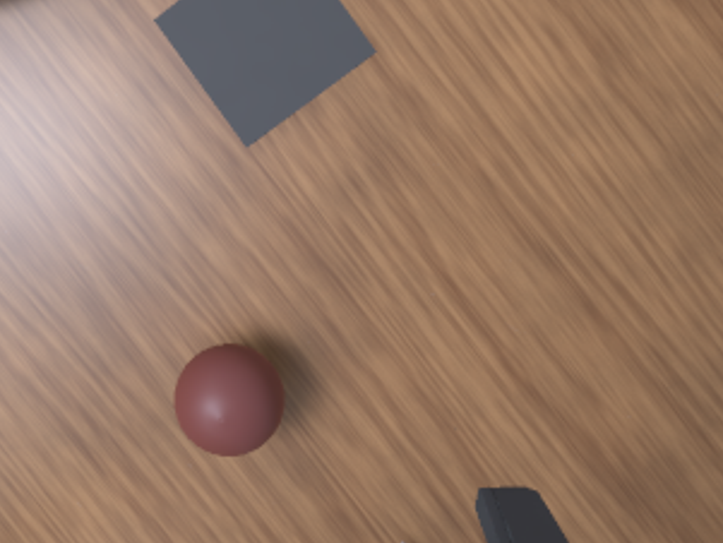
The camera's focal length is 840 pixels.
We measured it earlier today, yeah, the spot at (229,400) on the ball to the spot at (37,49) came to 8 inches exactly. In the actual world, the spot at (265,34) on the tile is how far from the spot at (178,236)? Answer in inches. 4
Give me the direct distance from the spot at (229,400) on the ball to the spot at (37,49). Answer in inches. 8
